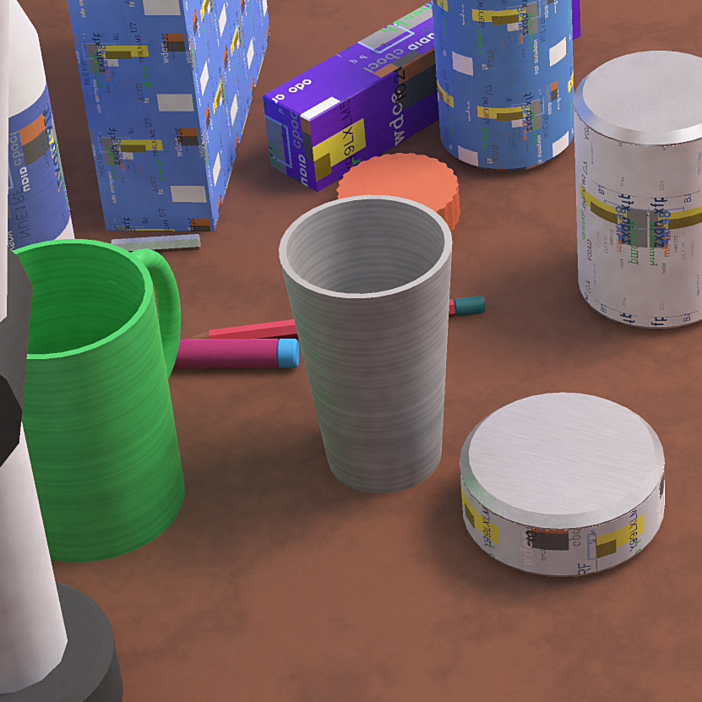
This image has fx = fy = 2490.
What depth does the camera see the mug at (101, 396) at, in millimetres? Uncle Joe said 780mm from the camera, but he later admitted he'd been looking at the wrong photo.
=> About 1006mm.
